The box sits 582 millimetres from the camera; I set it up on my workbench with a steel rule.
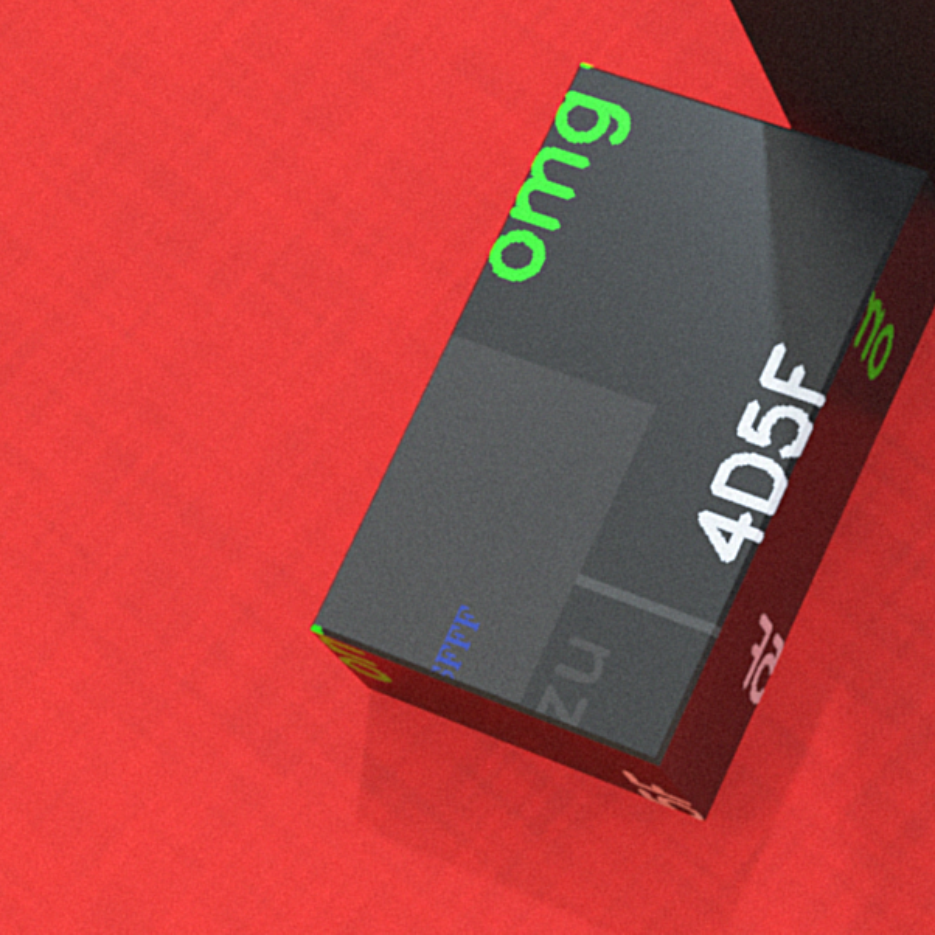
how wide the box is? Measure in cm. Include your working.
Distance = 58.2 cm (from the question)
Edge pixels: (448, 340), (841, 516)
Size in the image = √((841 - 448)² + (516 - 340)²) = 431 px
Focal length ≈ 3970 px
Real size = distance × size in the image / focal length = 58.2 × 431 / 3970 = 6.3 cm
